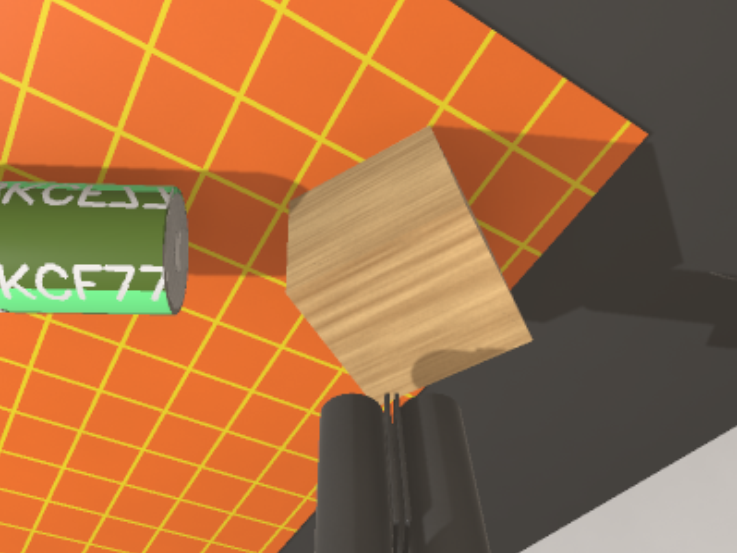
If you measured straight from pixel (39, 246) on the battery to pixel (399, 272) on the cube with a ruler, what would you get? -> approx. 82 mm
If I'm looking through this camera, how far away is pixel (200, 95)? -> approx. 149 mm
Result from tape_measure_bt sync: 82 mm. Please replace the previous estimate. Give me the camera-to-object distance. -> 82 mm
